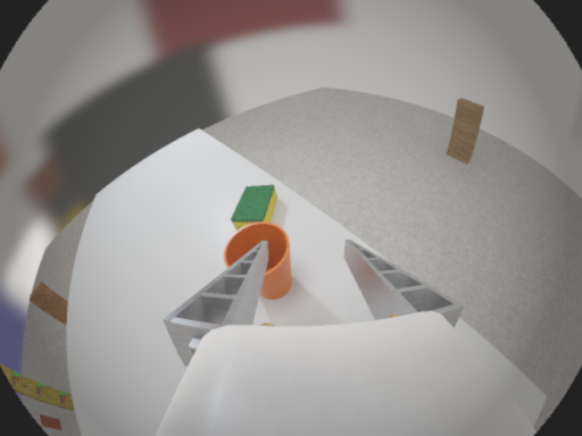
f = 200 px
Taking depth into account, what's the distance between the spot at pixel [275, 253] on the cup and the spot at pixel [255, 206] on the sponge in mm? 119 millimetres.
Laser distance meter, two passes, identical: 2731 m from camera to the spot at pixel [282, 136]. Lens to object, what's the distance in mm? It looks closer to 2731 millimetres, so I'd double-check that 2731 m.
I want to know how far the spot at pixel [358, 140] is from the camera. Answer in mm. 2335 millimetres.
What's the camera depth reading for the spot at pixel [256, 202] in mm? 376 millimetres.
